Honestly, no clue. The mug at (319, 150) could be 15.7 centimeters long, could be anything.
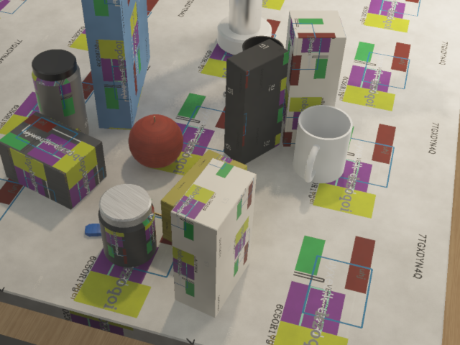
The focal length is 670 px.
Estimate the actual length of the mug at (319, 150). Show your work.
Distance ~ 101.8 cm
Opposite edges: (317, 182), (327, 105)
Apparent size = sqrt((327 - 317)**2 + (182 - 105)**2) = 78 px
Real size = distance * apparent size / focal length = 101.8 * 78 / 670 = 11.9 cm
